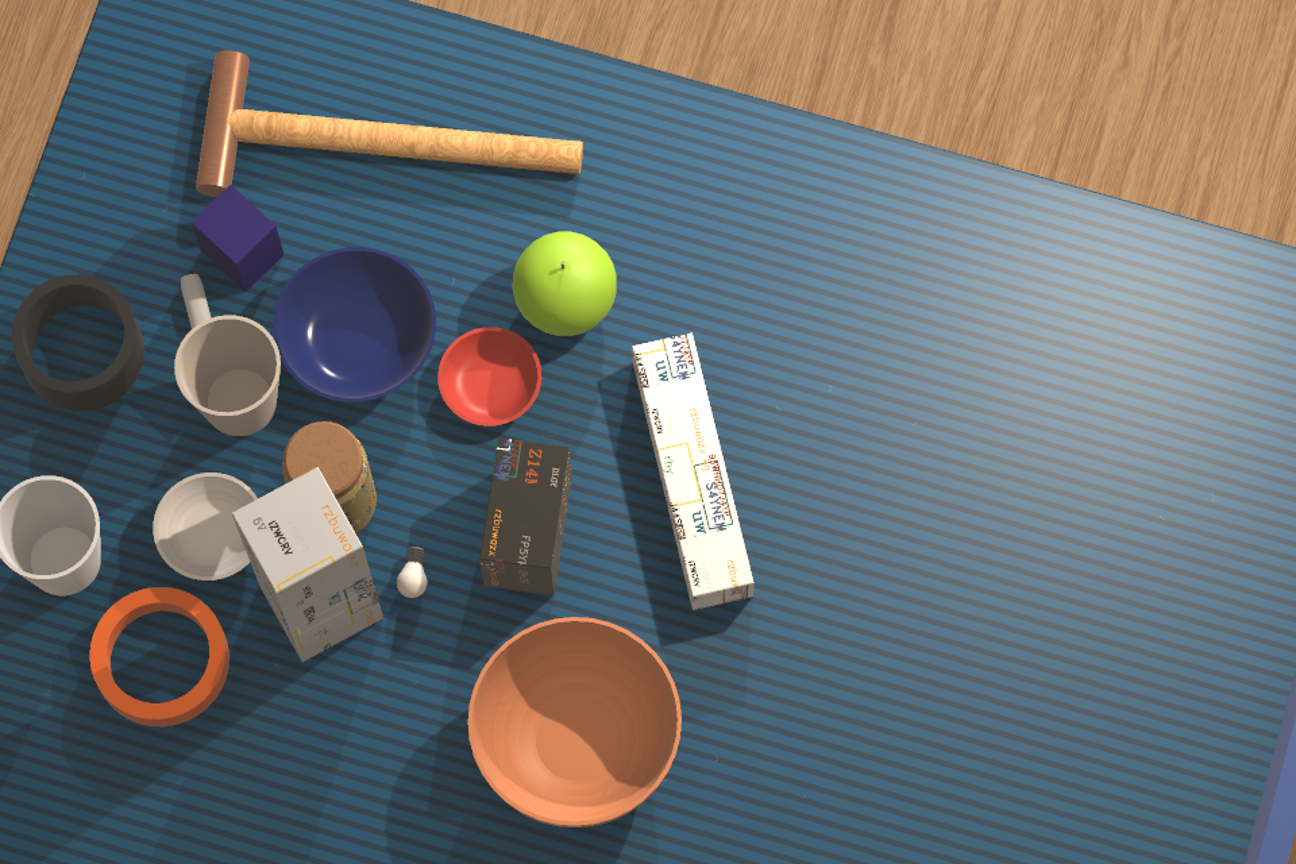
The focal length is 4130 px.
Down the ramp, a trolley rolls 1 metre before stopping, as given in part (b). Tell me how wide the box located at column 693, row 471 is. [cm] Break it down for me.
Depth ≈ 305.1 cm
Opposite edges: (662, 478), (723, 463)
Apparent span = sqrt((723 - 662)^2 + (478 - 463)^2) = 63 px
Actual span = depth * apparent span / focal length = 305.1 * 63 / 4130 = 4.7 cm
